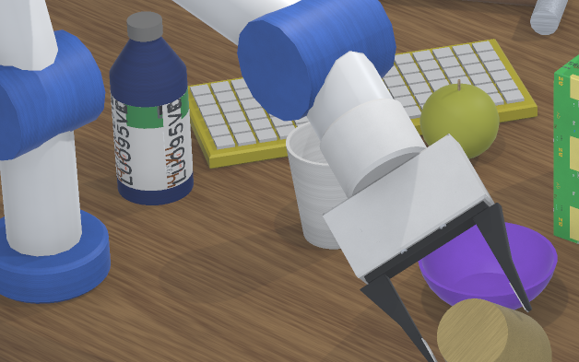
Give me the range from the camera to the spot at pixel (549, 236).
about 2.9 m
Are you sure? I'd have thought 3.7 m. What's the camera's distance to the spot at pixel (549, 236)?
about 2.9 m
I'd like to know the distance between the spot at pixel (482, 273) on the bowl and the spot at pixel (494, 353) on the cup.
about 0.4 m
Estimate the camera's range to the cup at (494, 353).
about 2.4 m
